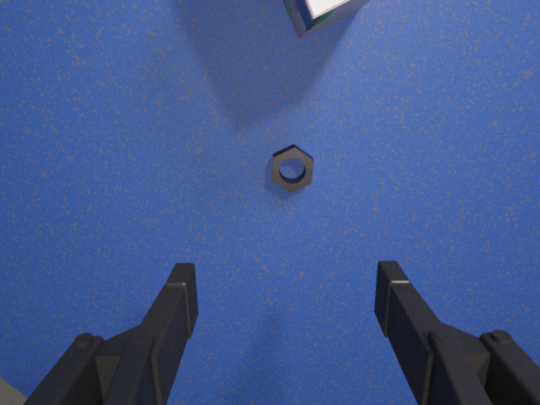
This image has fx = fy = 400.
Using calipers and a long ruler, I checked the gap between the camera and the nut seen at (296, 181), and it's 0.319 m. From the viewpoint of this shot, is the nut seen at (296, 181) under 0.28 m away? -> Nope.
